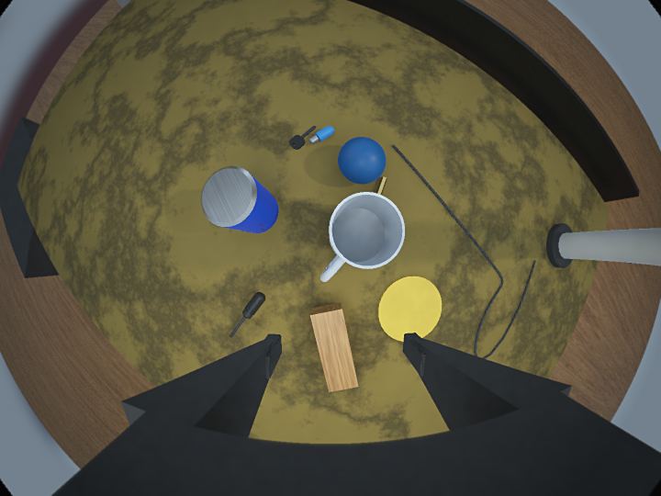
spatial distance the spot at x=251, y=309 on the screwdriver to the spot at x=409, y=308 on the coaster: 23.6 centimetres.
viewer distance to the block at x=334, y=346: 32.1 centimetres.
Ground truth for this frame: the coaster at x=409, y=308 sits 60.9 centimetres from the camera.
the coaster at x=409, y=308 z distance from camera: 60.9 centimetres.
